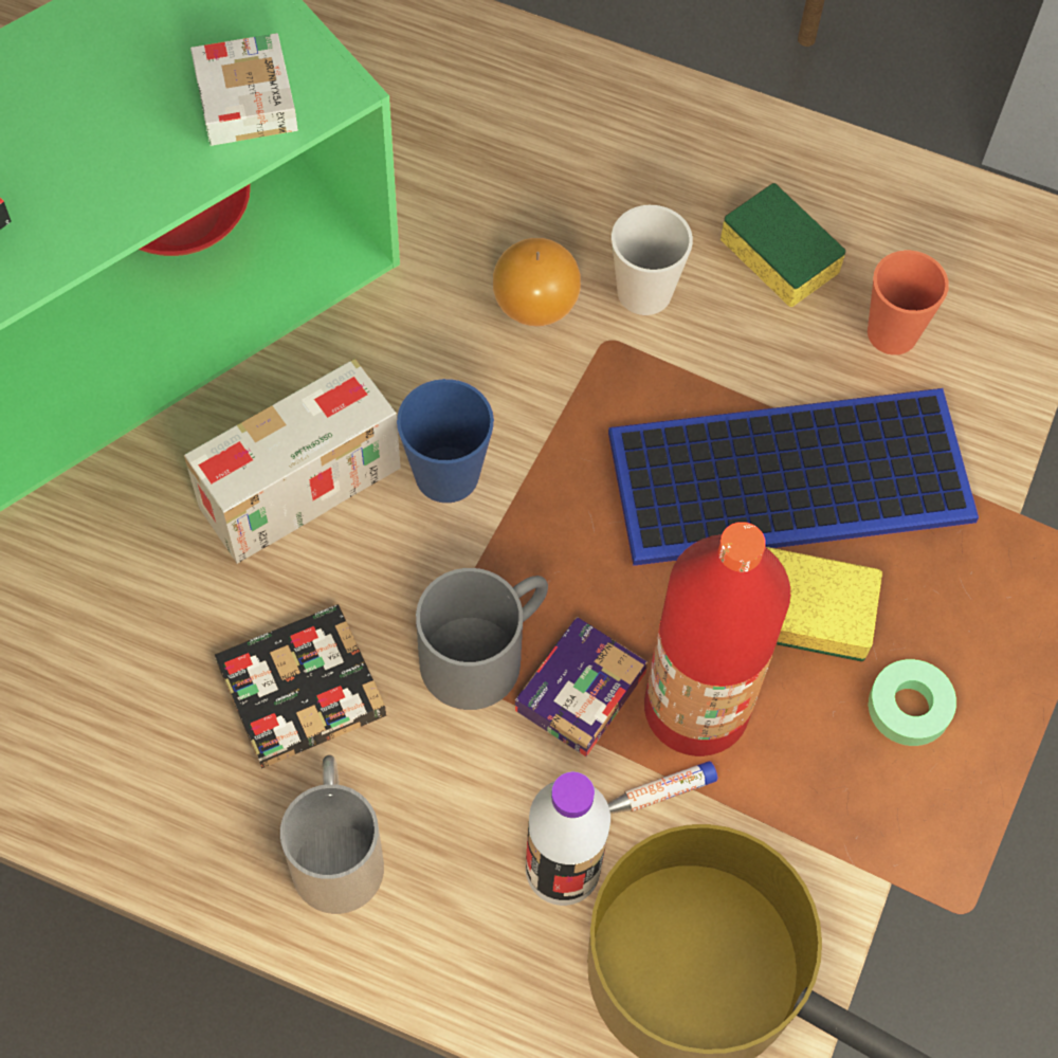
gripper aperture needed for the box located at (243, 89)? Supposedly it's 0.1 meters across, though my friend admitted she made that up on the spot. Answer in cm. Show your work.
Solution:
Distance from the camera ≈ 153.9 cm
Edges: (200, 97), (288, 80)
Apparent span = √((288 - 200)² + (97 - 80)²) = 90 px
Focal length ≈ 1950 px
True span = distance from the camera × apparent span / focal length = 153.9 × 90 / 1950 = 7.1 cm
